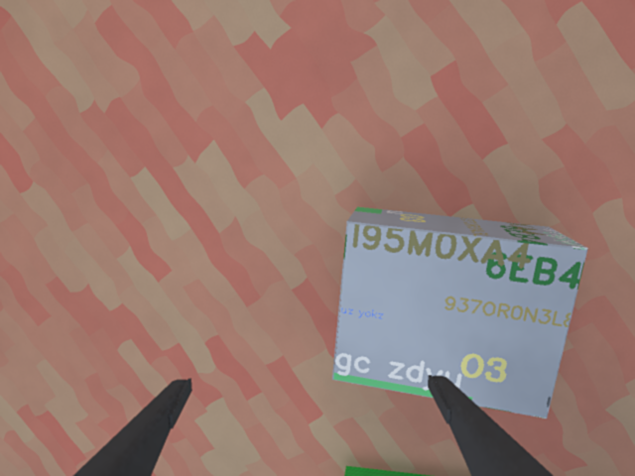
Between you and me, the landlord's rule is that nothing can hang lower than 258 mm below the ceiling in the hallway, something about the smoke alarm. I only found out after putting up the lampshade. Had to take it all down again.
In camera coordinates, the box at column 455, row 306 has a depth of 193 mm.
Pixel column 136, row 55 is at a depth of 250 mm.
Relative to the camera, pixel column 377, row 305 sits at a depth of 201 mm.
